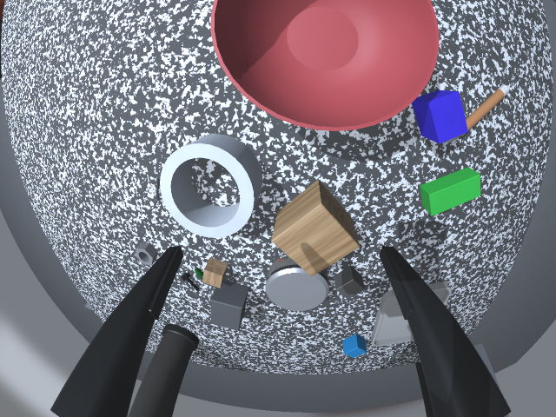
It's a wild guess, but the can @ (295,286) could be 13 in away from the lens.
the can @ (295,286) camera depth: 11.2 in
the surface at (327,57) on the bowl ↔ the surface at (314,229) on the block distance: 6.6 in
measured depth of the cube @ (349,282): 11.1 in
